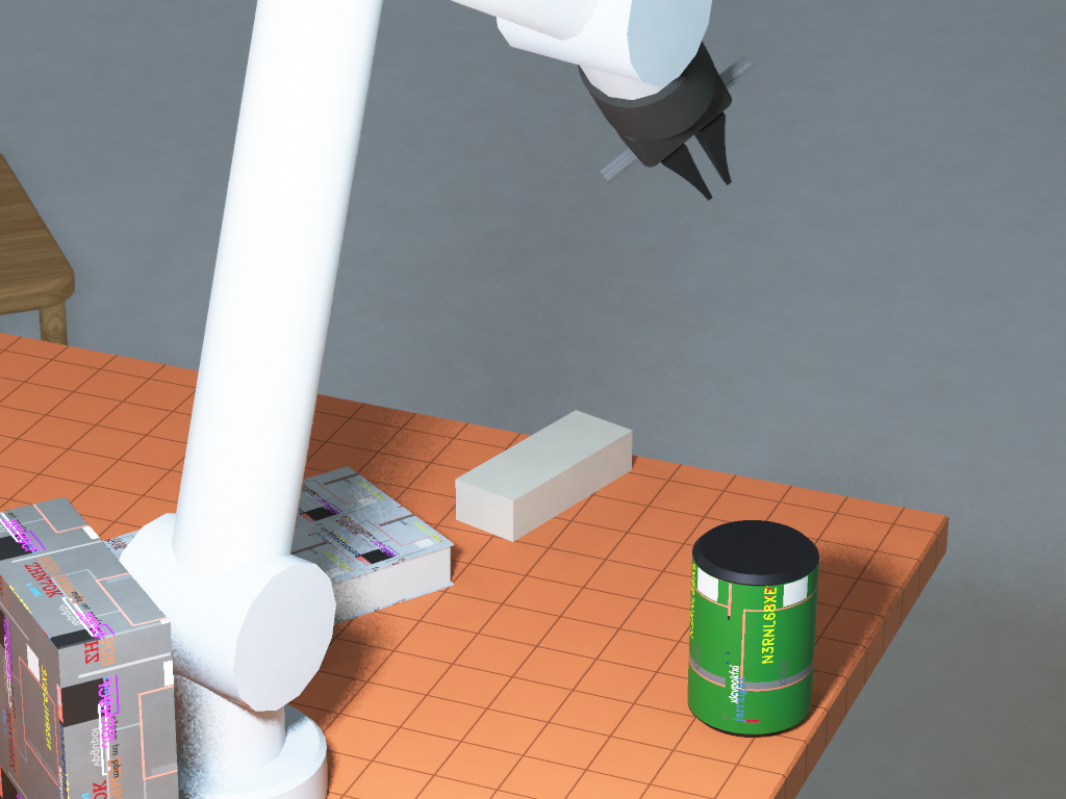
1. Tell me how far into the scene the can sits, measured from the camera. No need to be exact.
Roughly 2 m from the viewpoint.
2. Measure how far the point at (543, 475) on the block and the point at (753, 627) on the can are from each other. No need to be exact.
Somewhere around 0.3 m.
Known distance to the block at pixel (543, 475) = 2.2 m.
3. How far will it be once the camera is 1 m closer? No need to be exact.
It works out to 1.2 m.
